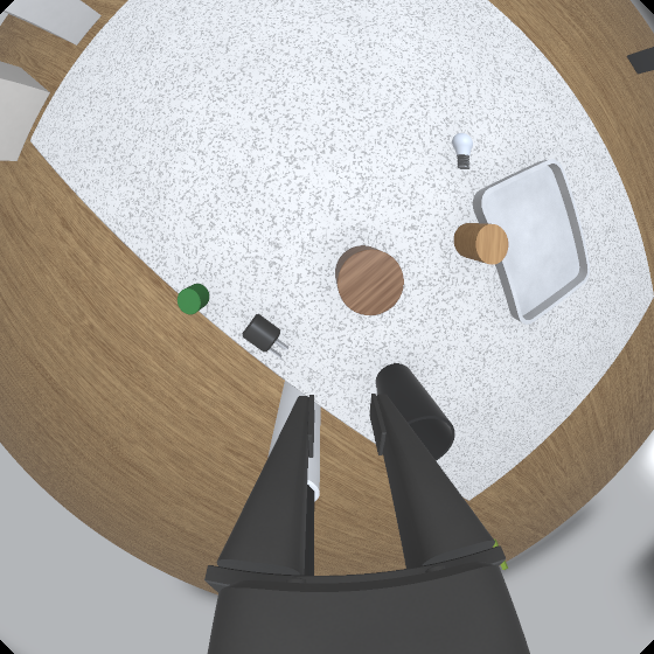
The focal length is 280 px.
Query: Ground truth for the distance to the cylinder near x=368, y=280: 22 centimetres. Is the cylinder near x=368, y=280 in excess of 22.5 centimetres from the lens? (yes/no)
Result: No.
